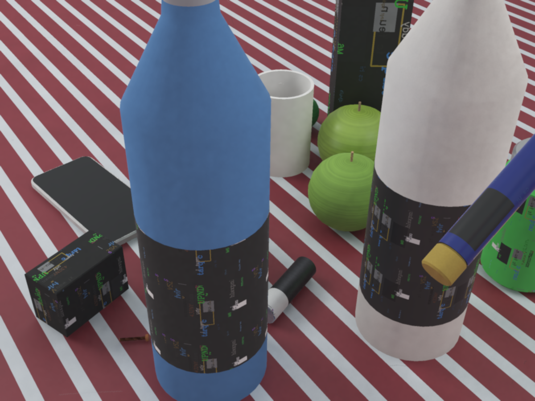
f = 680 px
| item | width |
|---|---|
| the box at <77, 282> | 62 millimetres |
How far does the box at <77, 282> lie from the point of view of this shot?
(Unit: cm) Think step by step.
Physical size = 6.2 cm (as stated)
Endpoints: (56, 253), (101, 310)
Size in pixels = √((101 − 56)² + (310 − 253)²) = 73 px
Depth = focal length × physical size / size in pixels = 680 × 6.2 / 73 = 57.8 cm
